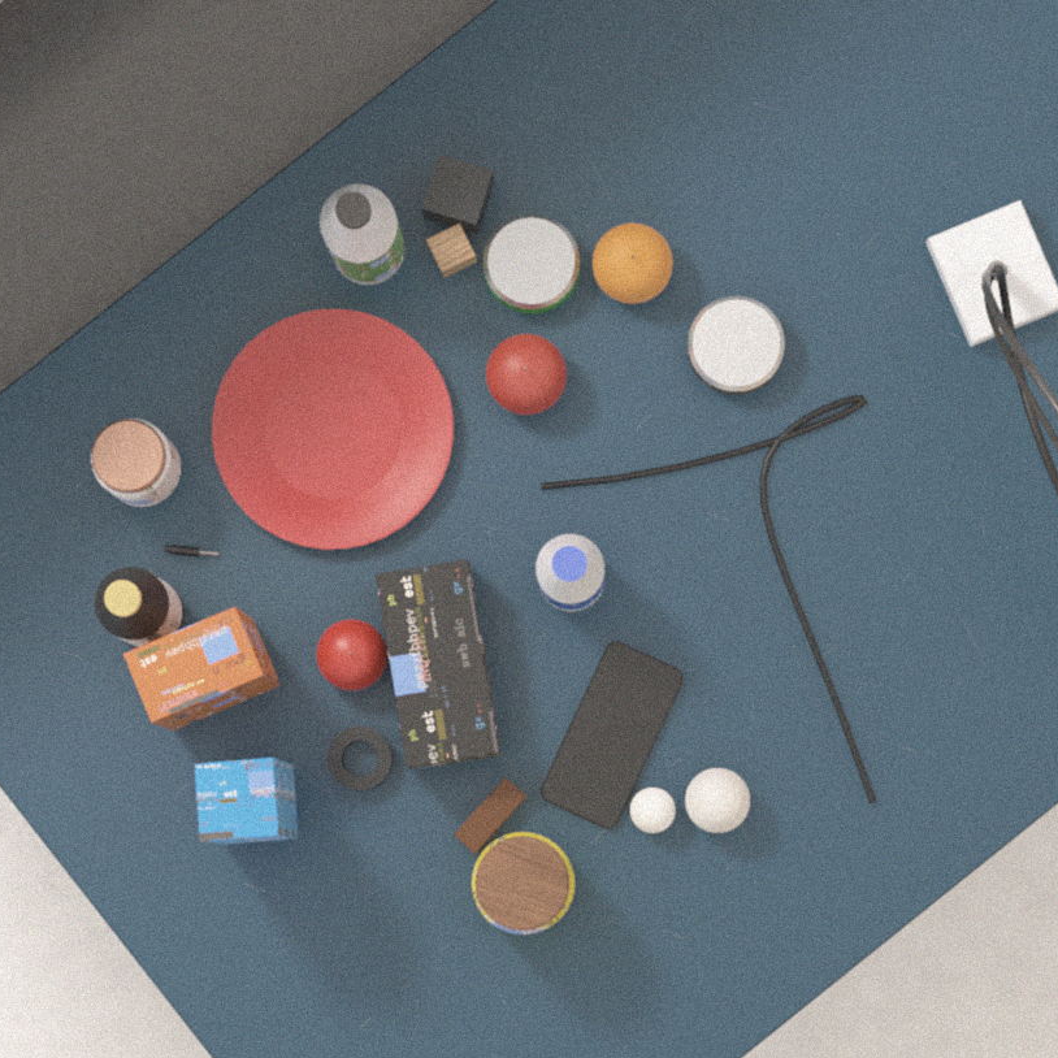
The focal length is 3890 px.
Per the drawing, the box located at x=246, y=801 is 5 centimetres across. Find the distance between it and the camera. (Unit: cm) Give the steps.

Real size = 5.0 cm (as stated)
Endpoints: (243, 761), (249, 841)
Size in pixels = √((249 - 243)² + (841 - 761)²) = 80 px
Depth = focal length · real size / size in pixels = 3890 · 5.0 / 80 = 243.1 cm
